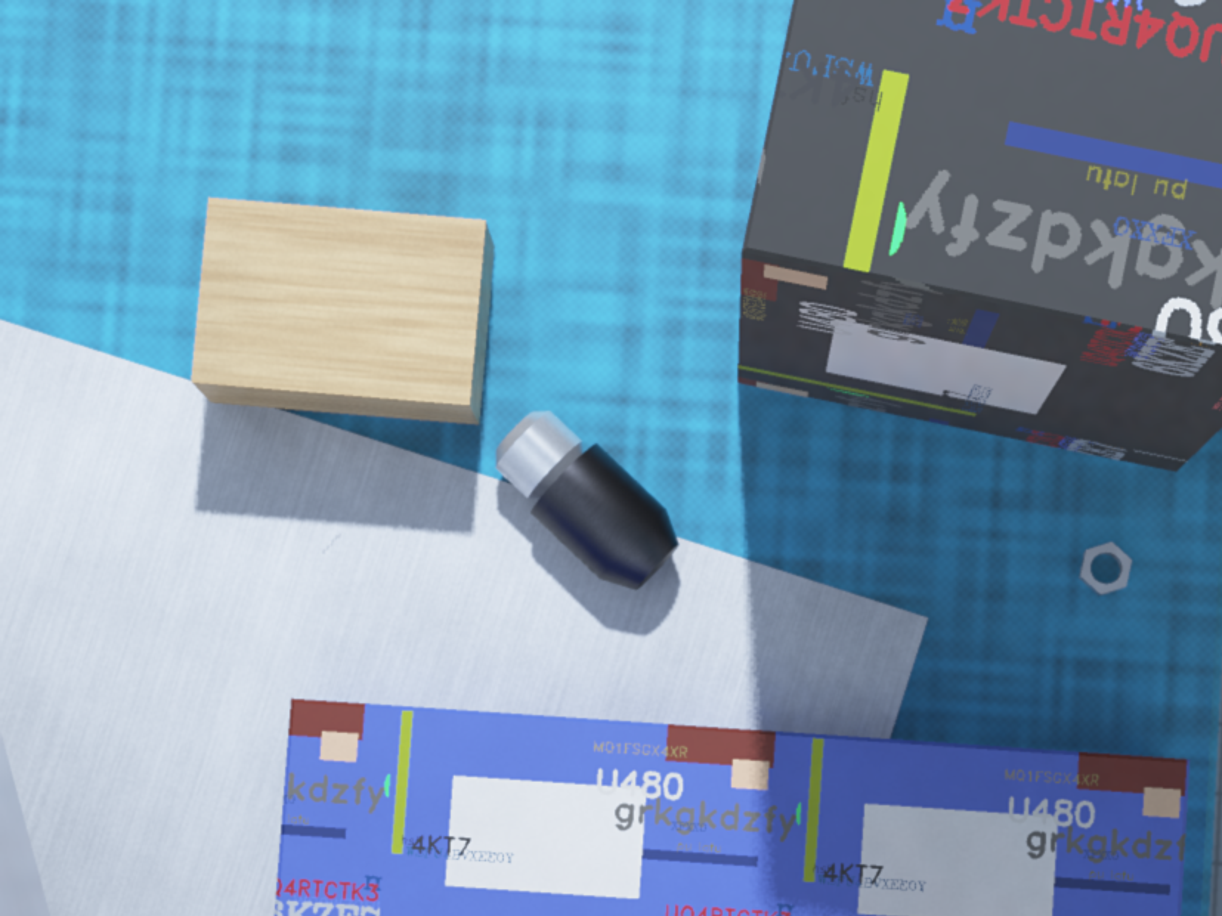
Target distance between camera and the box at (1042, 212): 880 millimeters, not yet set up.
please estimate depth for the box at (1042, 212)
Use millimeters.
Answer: About 710 millimeters.
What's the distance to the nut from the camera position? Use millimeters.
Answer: It's 877 millimeters away.
